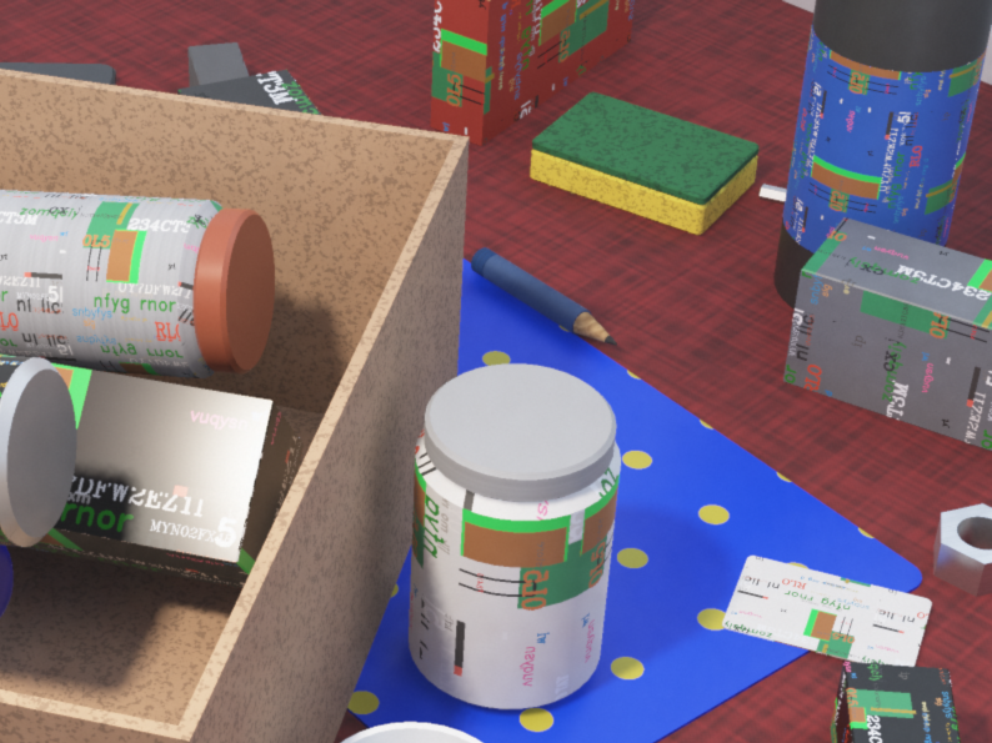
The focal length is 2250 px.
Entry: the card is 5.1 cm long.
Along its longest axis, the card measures 5.1 cm.
